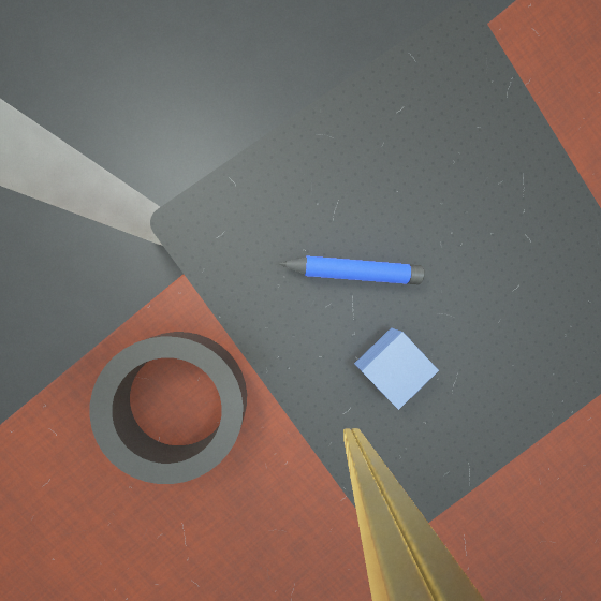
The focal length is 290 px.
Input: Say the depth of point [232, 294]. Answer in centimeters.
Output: 23
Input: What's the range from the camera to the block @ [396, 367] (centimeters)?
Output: 21.6
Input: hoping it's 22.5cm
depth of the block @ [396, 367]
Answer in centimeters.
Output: 21.6
